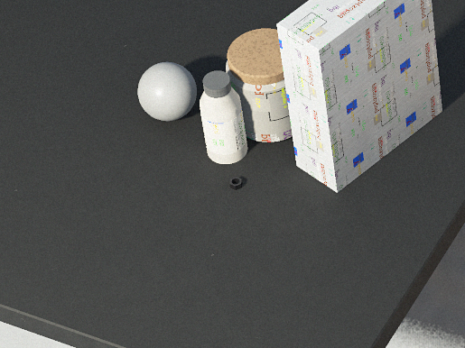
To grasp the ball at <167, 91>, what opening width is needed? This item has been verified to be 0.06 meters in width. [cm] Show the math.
Real size = 6.0 cm (as stated)
So the width is 6.0 cm.
